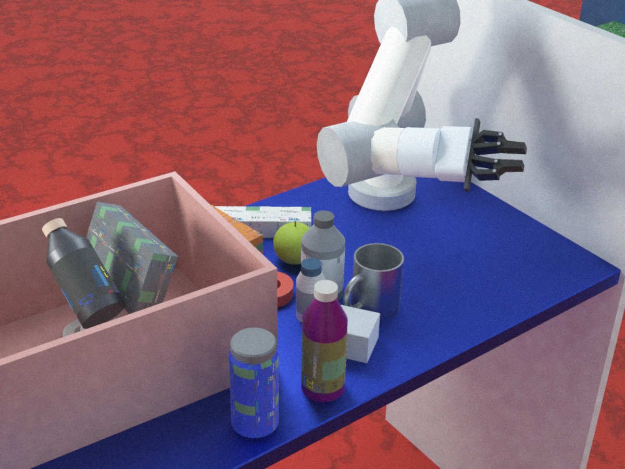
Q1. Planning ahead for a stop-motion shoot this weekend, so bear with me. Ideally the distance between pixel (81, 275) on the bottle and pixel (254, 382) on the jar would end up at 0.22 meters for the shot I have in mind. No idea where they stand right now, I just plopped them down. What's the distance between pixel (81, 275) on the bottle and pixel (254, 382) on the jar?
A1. It's about 0.262 meters.

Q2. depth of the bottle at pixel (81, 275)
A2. Around 1.239 meters.

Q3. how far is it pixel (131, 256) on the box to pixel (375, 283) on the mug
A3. My estimate is 0.359 meters.

